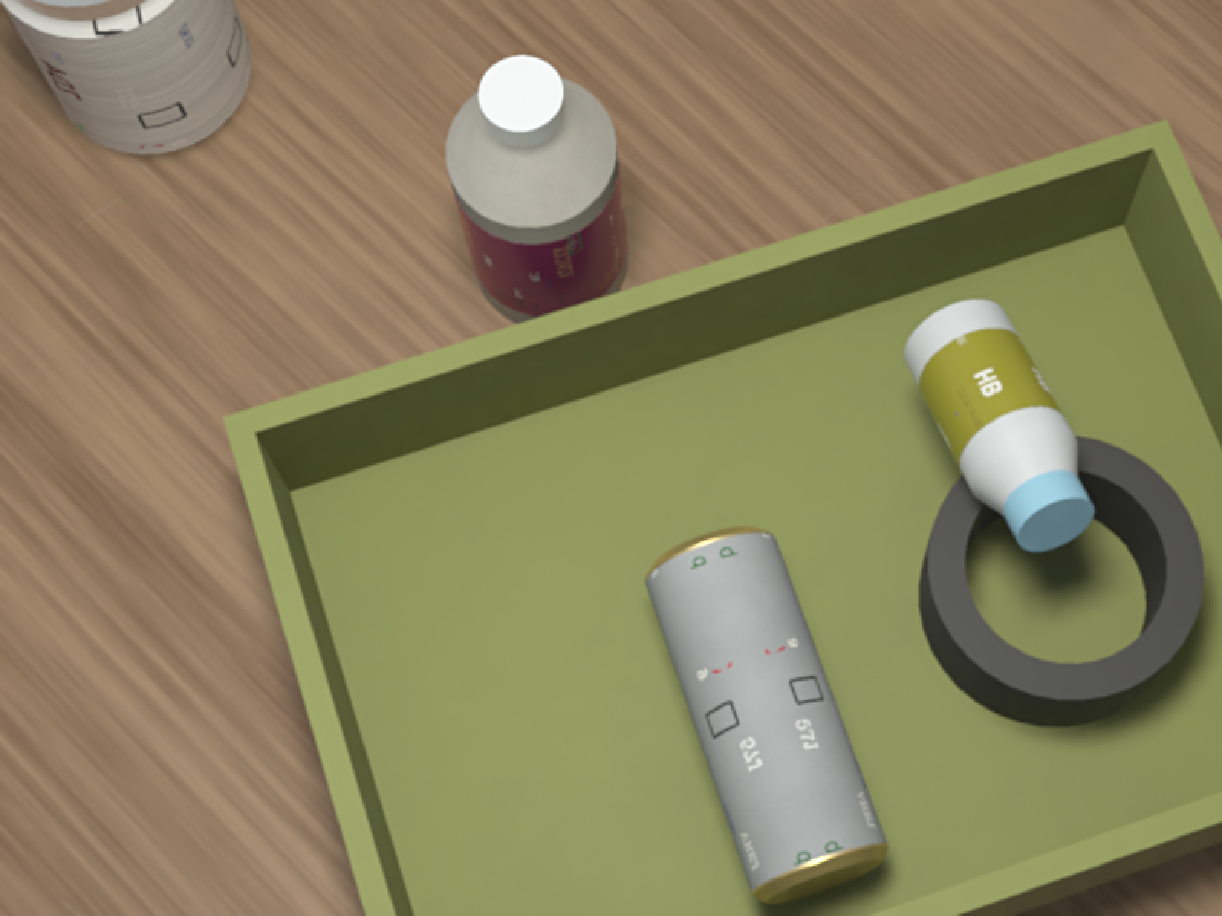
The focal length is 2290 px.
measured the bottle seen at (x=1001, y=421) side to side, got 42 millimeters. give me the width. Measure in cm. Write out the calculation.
True size ~ 4.2 cm (given)
There's nothing to calculate: the width is 4.2 cm.
